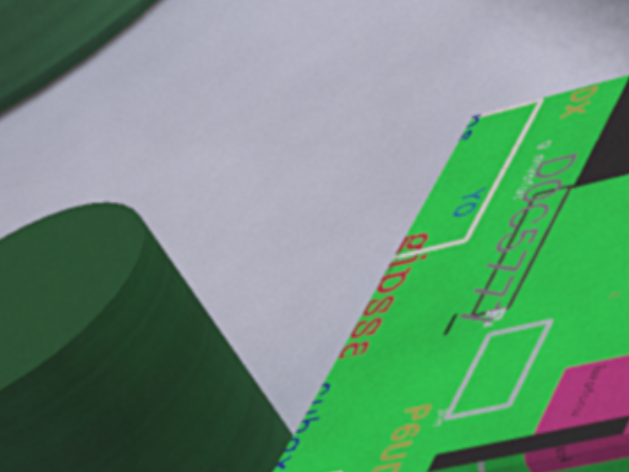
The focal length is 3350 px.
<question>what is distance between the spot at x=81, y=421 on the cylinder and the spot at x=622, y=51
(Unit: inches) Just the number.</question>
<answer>5</answer>
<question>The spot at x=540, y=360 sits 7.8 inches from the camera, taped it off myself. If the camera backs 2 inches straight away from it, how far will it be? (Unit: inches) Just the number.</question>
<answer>9.8</answer>
